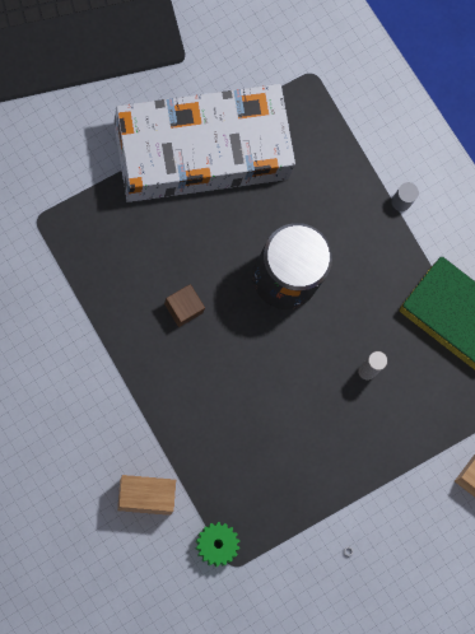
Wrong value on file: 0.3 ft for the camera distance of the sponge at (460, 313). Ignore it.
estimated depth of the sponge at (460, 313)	7.1 ft
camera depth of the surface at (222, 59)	7.3 ft
